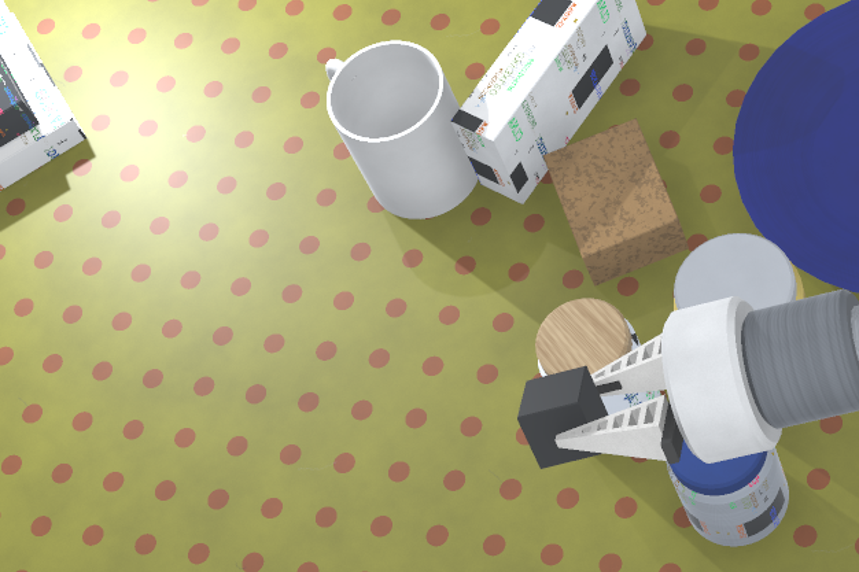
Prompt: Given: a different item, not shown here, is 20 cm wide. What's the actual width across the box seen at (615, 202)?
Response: 7 cm.

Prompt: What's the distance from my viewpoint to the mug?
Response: 173 cm.

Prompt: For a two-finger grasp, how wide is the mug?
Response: 8 cm.

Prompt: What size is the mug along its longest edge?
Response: 14 cm.

